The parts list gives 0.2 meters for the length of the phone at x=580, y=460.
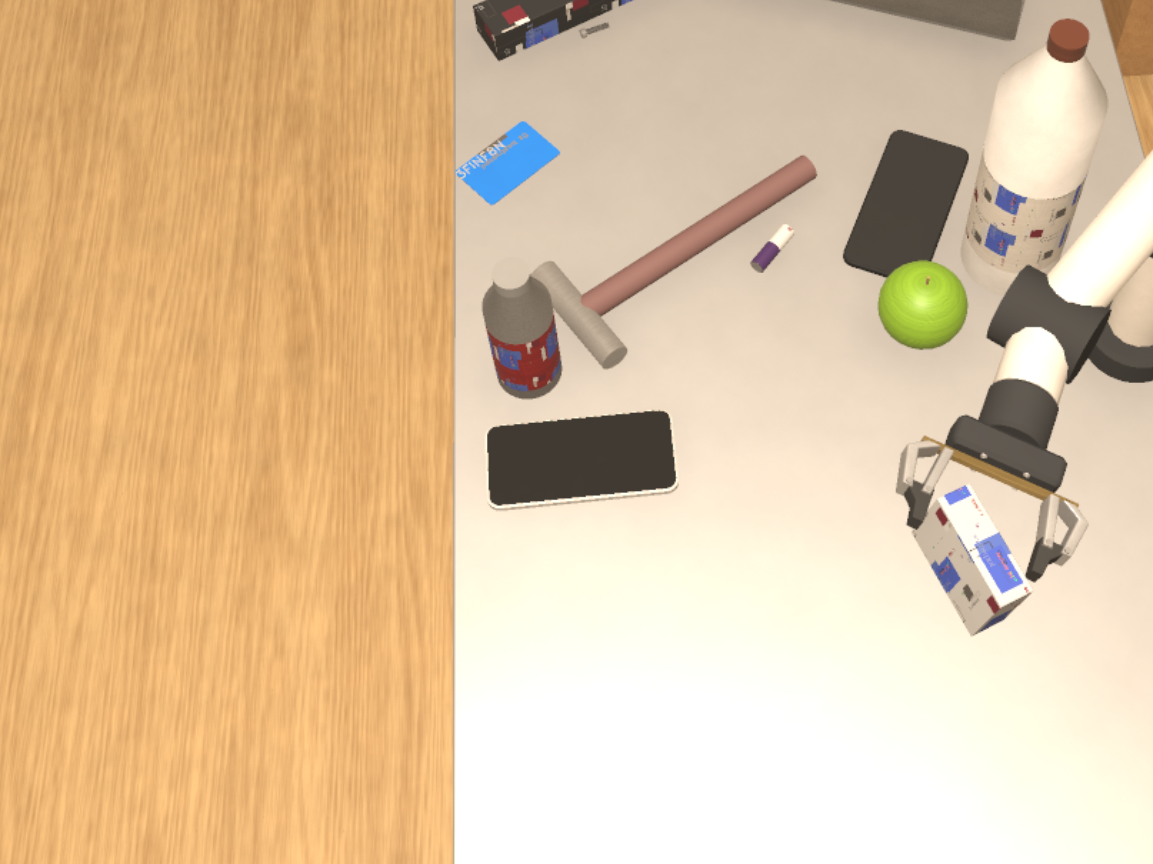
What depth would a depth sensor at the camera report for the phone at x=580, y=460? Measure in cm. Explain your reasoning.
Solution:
True span ≈ 20.0 cm (from the question)
Opposite edges: (486, 469), (675, 450)
Span in the image = √((675 − 486)² + (469 − 450)²) = 190 px
Focal length ≈ 1680 px
Distance from the camera = focal length × true span ÷ span in the image = 1680 × 20.0 ÷ 190 = 176.8 cm
